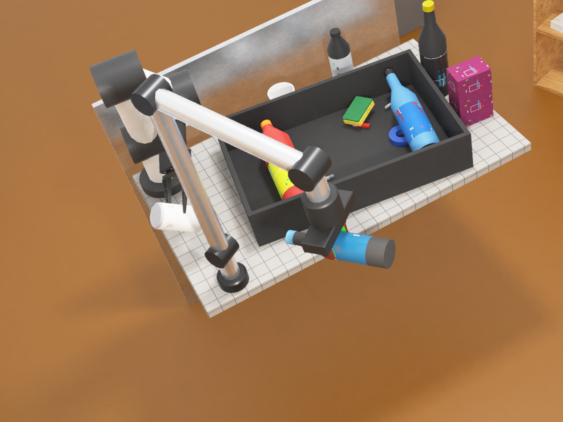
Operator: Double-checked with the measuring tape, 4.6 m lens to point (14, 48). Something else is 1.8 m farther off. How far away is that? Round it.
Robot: 6.4 m
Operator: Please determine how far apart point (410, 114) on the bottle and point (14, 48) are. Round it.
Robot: Approx. 2.9 m
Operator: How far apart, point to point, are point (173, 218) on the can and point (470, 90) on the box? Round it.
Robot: Approx. 0.8 m
